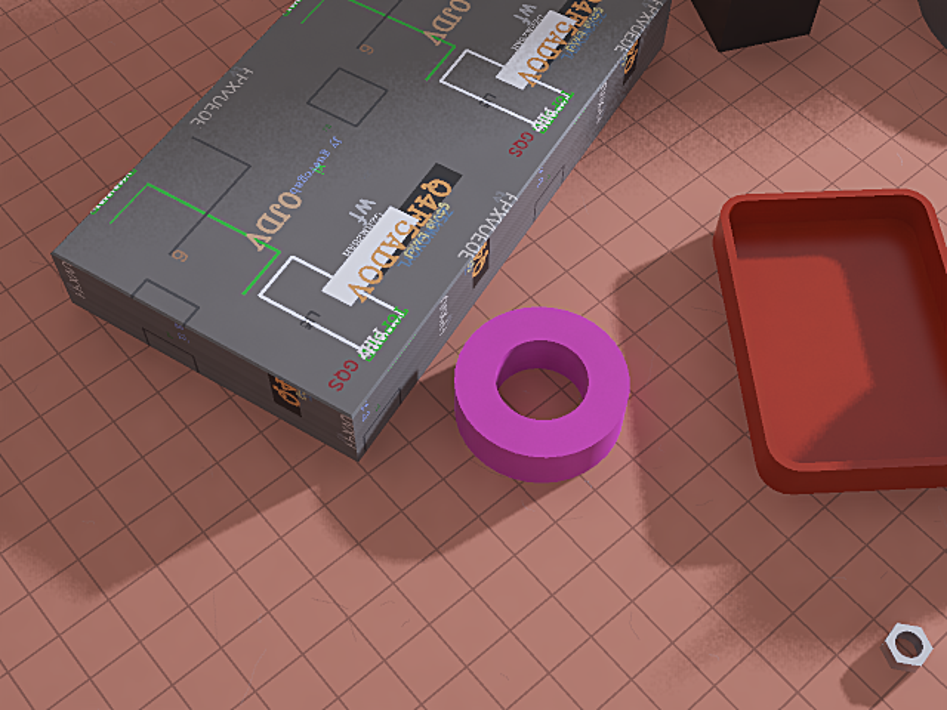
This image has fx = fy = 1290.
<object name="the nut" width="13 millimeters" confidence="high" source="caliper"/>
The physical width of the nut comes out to 13 millimeters.
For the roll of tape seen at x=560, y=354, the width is 59 millimeters.
